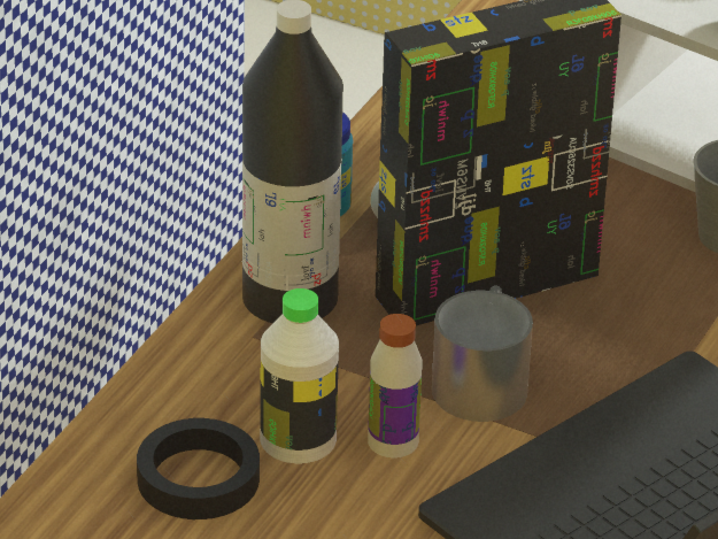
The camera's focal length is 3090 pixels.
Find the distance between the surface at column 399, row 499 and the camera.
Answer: 261 centimeters
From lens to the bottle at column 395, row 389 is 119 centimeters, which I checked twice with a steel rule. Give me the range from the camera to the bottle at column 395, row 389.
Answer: 119 centimeters
